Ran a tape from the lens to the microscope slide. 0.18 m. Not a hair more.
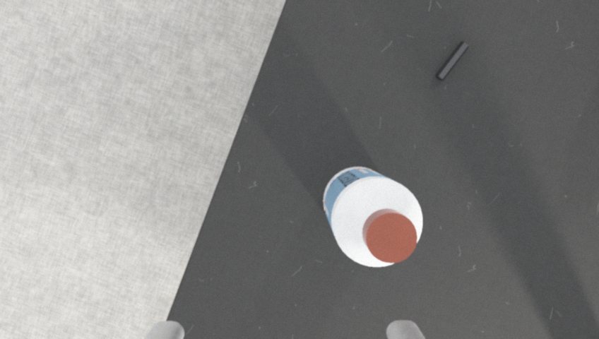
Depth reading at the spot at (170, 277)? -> 1.291 m
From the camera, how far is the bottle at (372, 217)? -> 0.238 m
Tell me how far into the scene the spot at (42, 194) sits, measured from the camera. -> 1.258 m
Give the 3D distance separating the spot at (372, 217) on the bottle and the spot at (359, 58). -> 0.164 m
